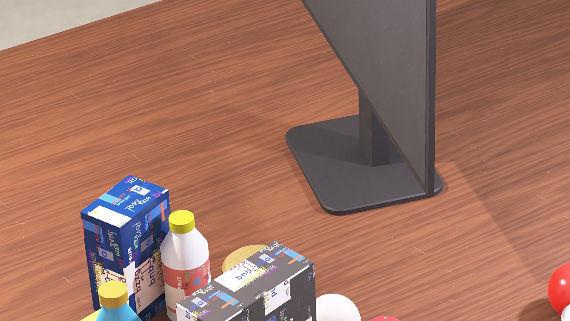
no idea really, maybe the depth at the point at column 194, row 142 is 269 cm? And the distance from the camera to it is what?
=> 230 cm
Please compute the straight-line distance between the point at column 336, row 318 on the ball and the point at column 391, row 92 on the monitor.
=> 31 cm
